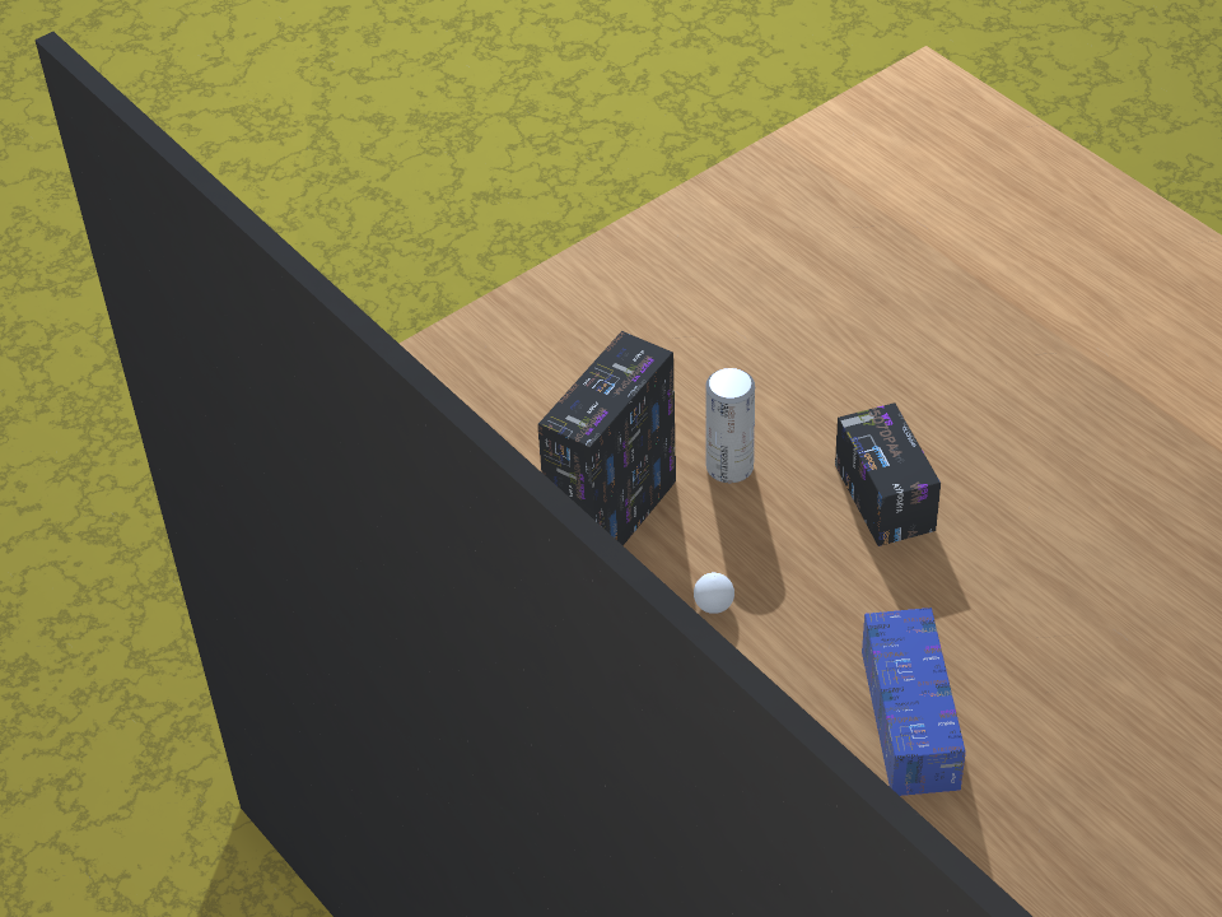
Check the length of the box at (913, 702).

0.19 meters.

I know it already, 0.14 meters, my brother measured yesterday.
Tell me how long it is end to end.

0.14 meters.

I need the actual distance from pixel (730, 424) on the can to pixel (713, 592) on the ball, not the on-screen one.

0.14 meters.

